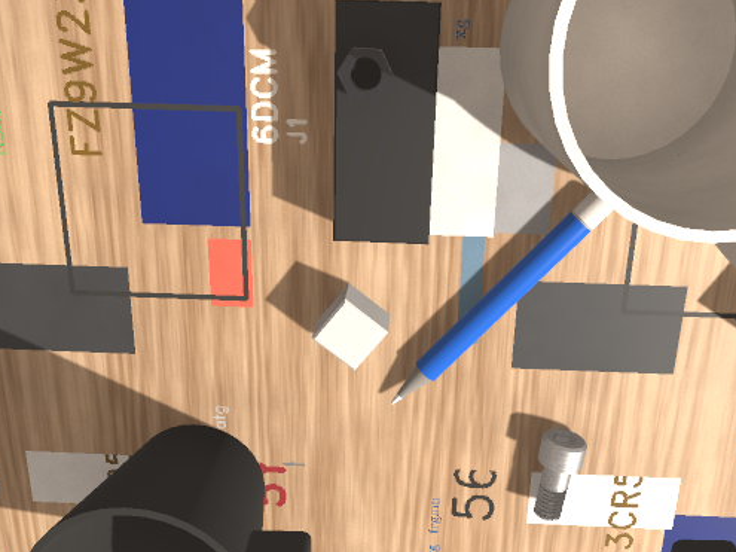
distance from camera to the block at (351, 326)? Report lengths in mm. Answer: 299 mm
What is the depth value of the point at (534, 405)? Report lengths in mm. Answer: 327 mm
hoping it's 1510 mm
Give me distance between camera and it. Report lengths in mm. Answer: 327 mm
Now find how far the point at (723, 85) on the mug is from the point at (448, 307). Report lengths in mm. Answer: 130 mm
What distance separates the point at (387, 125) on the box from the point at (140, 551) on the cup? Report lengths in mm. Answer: 211 mm
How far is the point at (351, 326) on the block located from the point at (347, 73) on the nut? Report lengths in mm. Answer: 95 mm
